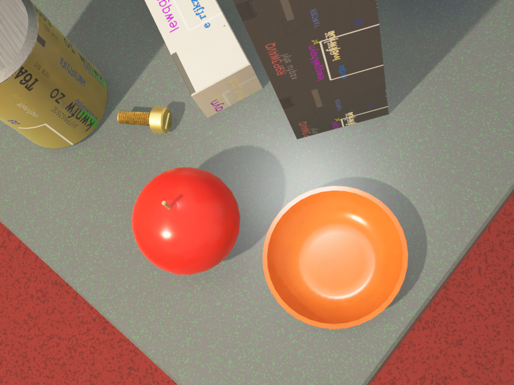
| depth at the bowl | 44.1 cm |
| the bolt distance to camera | 48.4 cm |
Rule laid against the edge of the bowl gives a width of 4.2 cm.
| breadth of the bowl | 4.2 cm |
